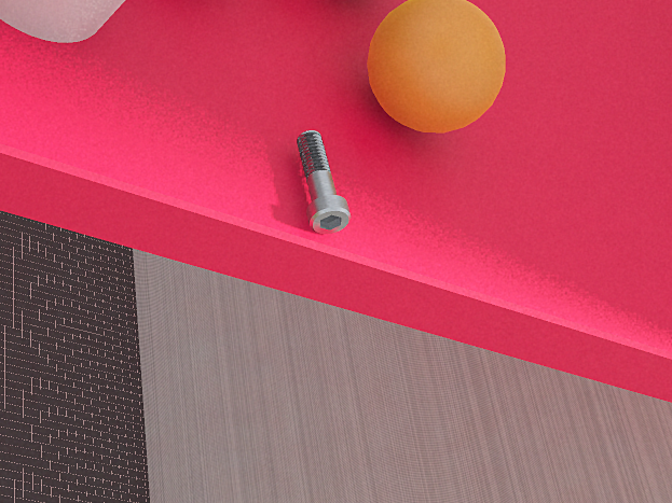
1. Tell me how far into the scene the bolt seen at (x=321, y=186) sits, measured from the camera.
20.8 inches
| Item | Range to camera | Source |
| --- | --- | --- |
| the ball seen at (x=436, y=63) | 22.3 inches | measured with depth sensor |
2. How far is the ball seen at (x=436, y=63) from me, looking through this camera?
22.3 inches
